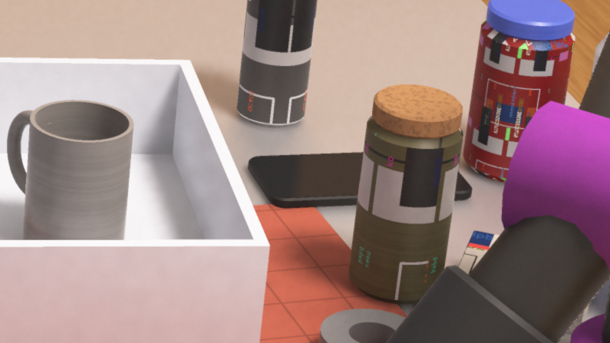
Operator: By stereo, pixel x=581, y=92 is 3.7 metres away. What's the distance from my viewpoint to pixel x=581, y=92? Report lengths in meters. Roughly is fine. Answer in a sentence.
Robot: It's 3.7 metres away.
